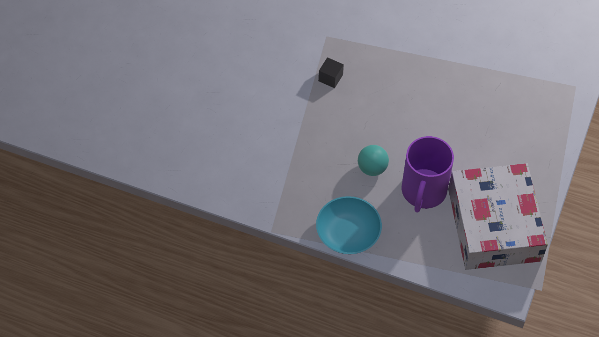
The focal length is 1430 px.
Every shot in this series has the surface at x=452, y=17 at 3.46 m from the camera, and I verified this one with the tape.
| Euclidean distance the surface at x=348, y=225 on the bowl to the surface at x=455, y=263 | 0.25 m |
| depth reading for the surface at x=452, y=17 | 3.46 m |
